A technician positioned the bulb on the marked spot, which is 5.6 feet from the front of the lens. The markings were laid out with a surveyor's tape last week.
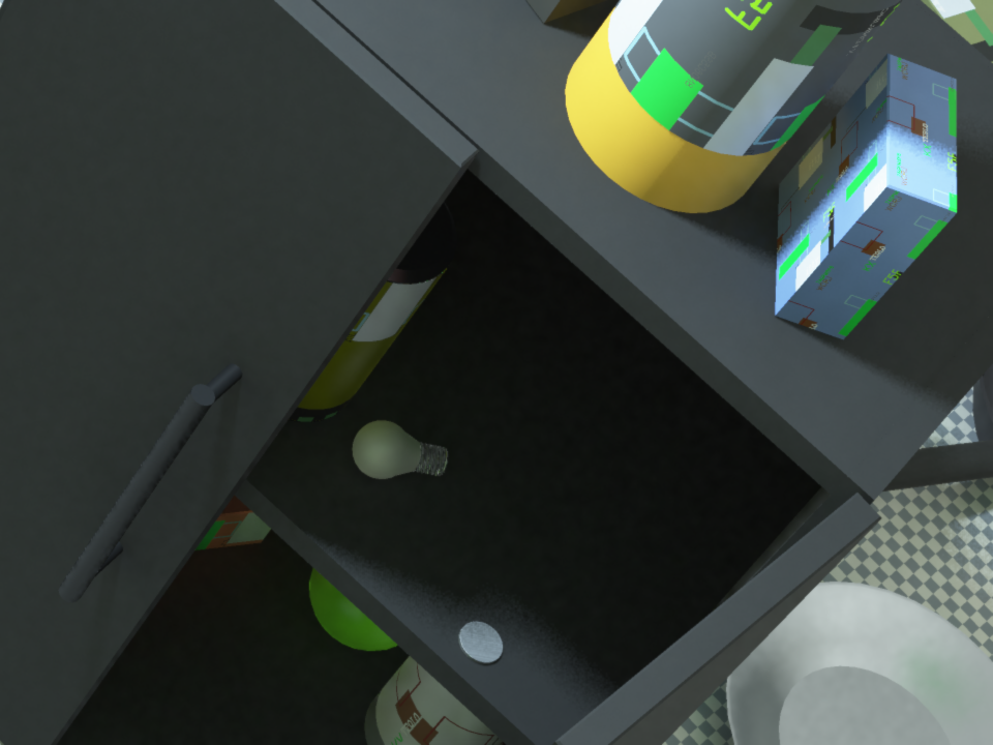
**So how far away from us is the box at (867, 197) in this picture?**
approximately 4.8 feet

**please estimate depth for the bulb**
5.6 feet

